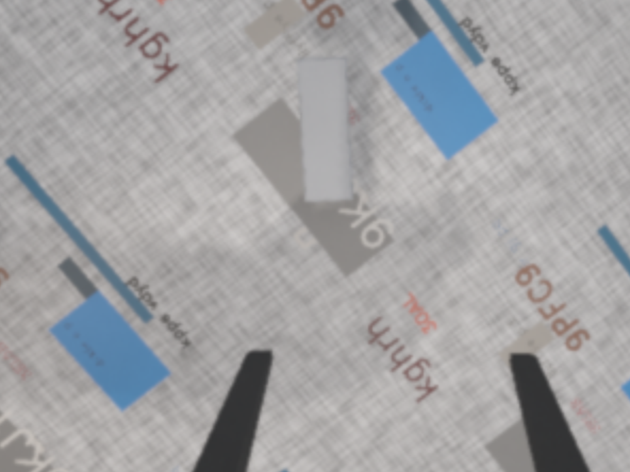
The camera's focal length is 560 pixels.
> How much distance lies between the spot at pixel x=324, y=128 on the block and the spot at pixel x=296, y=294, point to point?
0.1 metres.
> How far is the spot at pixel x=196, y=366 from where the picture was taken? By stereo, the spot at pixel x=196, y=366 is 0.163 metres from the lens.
0.163 metres.
